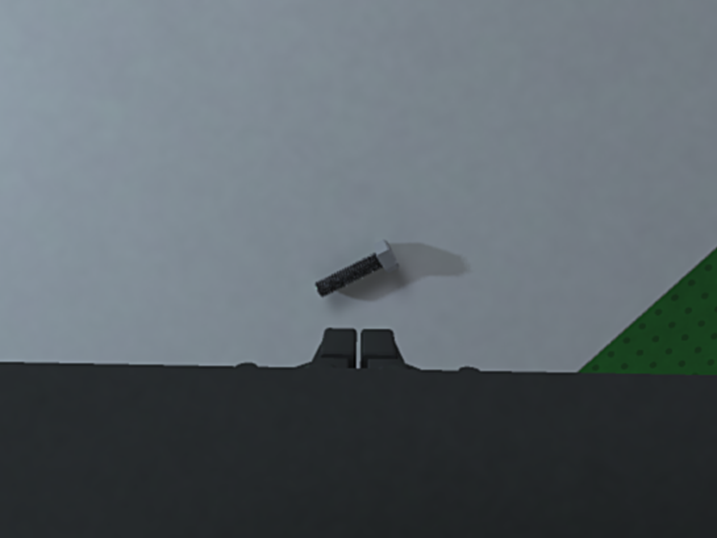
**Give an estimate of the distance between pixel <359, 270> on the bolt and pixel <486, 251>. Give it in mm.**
57 mm.

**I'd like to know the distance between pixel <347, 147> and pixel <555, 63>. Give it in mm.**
90 mm.

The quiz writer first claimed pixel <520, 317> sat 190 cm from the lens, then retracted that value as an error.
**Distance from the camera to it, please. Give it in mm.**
210 mm.

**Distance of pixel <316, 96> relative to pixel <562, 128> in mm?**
103 mm.

